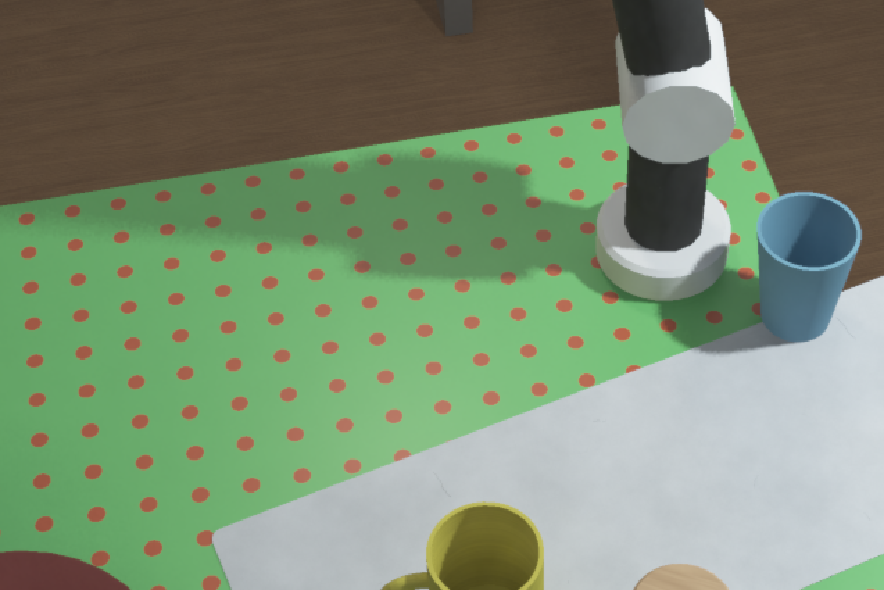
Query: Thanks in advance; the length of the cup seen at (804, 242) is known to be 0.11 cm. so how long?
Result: It looks closer to 0.11 m, so I'd double-check that 0.11 cm.
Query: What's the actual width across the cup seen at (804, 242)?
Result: About 0.07 m.
